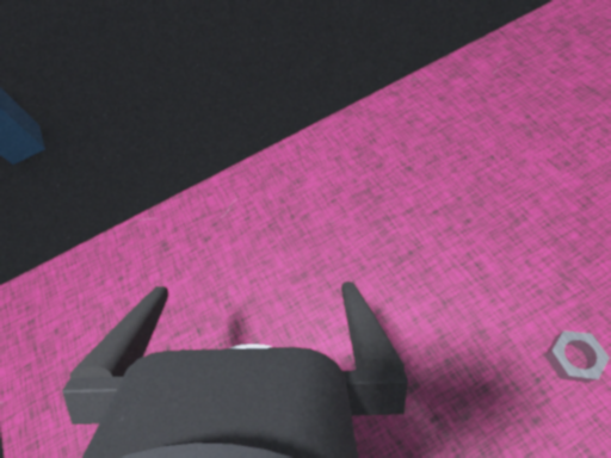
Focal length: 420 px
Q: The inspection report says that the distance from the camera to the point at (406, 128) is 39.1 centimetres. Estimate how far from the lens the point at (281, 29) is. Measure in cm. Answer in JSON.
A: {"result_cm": 184.3}
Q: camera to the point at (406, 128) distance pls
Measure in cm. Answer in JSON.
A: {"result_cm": 39.1}
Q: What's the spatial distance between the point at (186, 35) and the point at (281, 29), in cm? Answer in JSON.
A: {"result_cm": 45.1}
